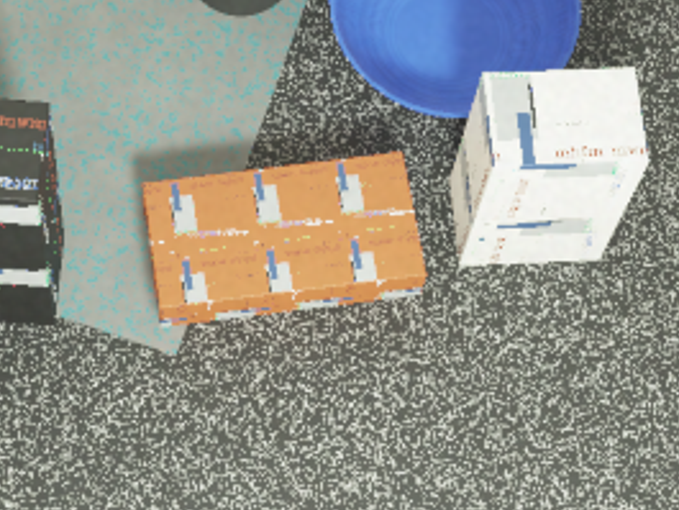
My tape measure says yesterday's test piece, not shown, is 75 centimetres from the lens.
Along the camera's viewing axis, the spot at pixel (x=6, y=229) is 127 centimetres out.
